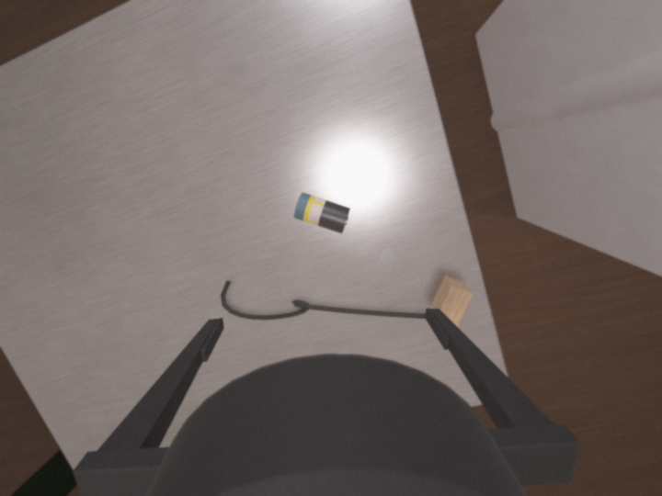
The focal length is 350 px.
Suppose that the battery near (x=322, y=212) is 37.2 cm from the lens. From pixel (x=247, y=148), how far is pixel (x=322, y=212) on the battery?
Around 11.6 cm.
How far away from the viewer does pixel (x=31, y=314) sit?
Around 48.6 cm.
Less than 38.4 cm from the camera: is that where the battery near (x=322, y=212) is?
Yes.
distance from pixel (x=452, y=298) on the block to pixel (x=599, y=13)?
Around 54.8 cm.
